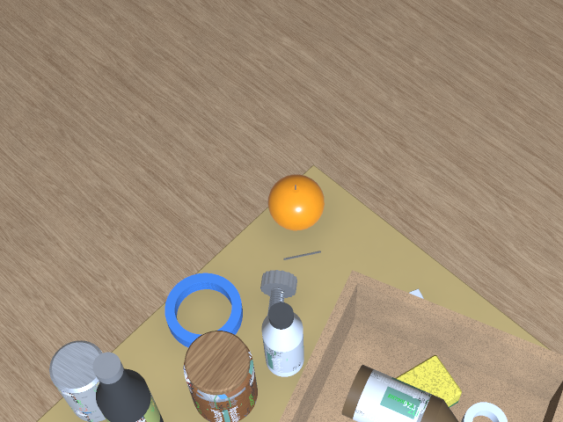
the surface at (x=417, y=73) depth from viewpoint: 2356 mm
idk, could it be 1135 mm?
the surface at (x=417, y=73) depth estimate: 2356 mm
